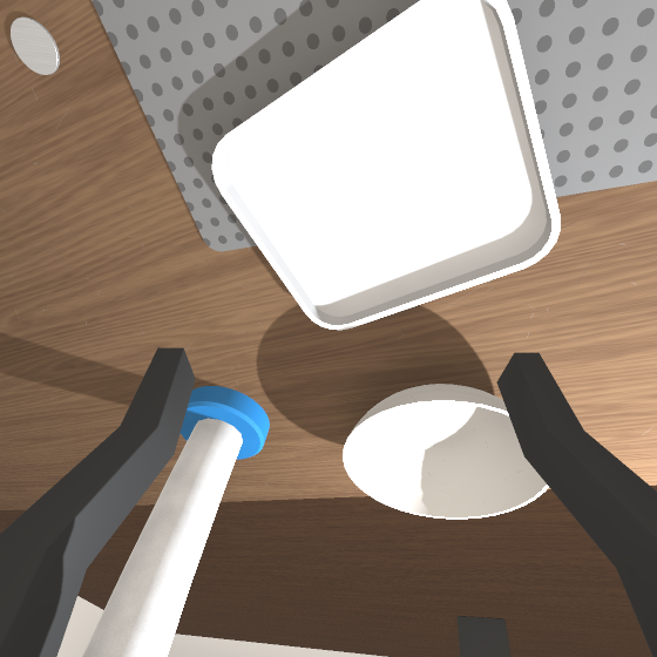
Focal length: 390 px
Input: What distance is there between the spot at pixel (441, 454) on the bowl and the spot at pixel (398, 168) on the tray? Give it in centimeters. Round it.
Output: 26 cm or so.
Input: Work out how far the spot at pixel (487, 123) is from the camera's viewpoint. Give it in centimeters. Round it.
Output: Depth: 19 cm.
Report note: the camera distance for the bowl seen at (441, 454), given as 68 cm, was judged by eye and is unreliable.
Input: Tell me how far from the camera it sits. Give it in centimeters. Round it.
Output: It's 36 cm away.
